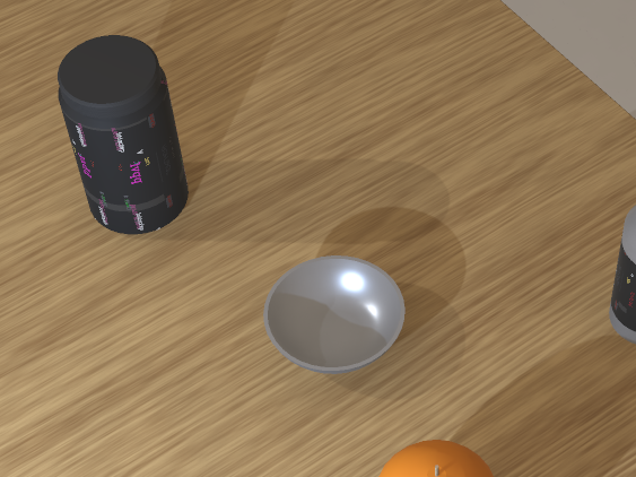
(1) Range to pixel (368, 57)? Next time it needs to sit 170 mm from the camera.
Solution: roughly 1275 mm
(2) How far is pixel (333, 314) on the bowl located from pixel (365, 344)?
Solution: roughly 36 mm
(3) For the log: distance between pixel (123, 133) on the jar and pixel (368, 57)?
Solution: roughly 284 mm
